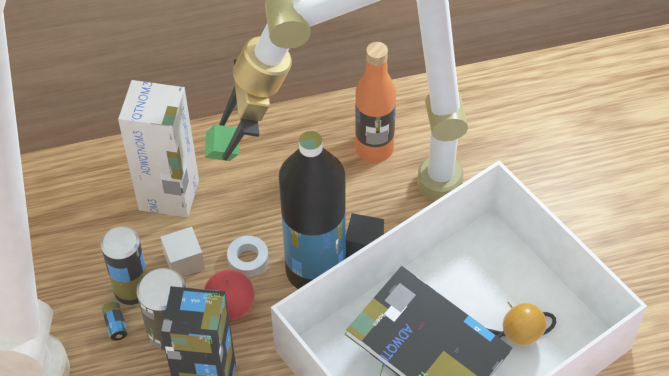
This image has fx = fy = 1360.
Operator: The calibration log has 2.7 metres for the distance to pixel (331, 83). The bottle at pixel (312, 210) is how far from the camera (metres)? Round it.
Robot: Depth: 2.1 metres.
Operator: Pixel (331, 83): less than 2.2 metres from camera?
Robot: No
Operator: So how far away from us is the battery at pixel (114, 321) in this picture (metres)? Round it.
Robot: The camera is 2.3 metres from the battery at pixel (114, 321).
